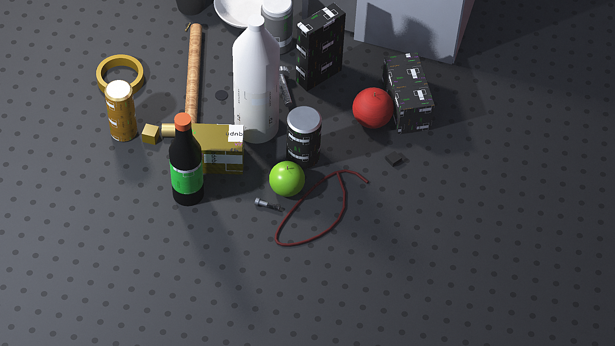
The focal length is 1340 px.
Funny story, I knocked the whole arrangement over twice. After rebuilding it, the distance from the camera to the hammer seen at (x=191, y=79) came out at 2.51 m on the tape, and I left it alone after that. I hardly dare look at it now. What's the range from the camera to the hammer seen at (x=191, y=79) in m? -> 2.51 m.
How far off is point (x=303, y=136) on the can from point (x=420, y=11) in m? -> 0.35 m.
